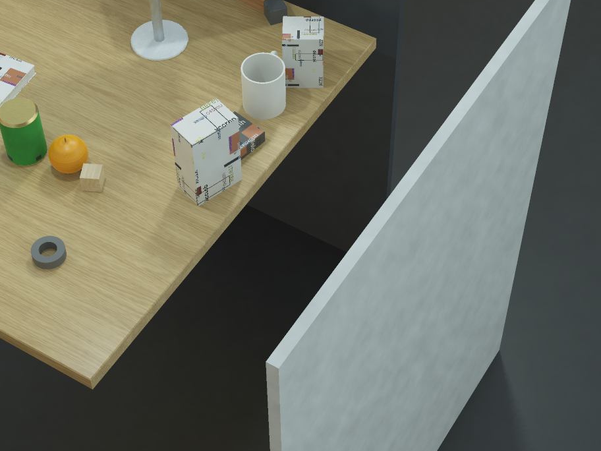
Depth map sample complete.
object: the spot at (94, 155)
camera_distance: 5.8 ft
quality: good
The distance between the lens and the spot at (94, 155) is 5.8 ft.
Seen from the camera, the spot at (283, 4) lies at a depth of 6.3 ft.
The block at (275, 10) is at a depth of 6.3 ft.
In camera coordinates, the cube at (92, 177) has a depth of 5.6 ft.
